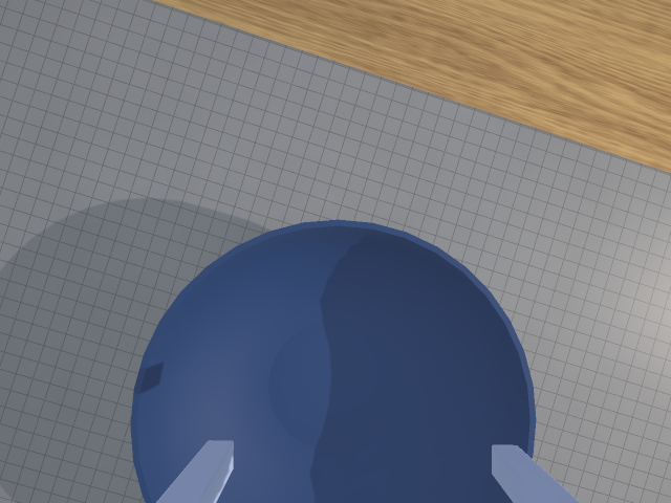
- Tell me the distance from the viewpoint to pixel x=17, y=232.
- 0.252 m
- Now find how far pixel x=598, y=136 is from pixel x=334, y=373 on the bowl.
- 1.12 m
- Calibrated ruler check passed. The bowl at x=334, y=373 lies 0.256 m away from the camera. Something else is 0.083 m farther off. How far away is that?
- 0.339 m
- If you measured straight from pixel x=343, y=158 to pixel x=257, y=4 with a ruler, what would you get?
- 0.973 m
